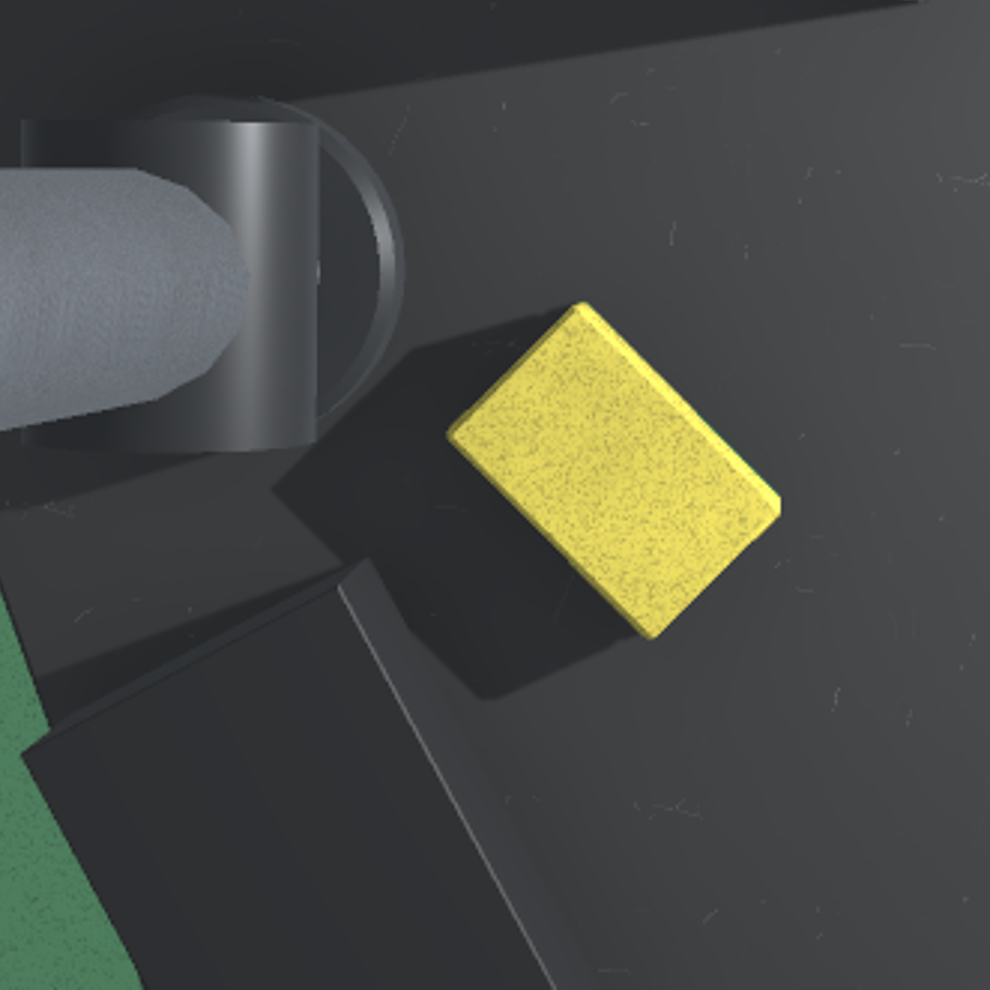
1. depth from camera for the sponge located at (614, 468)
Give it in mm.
That's 1045 millimeters.
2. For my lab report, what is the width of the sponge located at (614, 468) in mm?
It measures about 59 millimeters.
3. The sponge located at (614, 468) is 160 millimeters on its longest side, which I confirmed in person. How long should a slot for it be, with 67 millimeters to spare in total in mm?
That would be 227 millimeters.
